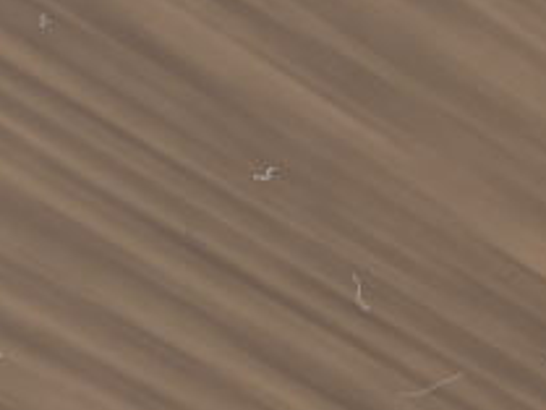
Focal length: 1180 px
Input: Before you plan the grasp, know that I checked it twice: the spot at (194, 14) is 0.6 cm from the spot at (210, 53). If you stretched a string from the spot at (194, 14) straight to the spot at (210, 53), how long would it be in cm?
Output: 0.6 cm.
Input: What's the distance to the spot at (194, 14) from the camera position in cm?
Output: 16.8 cm.
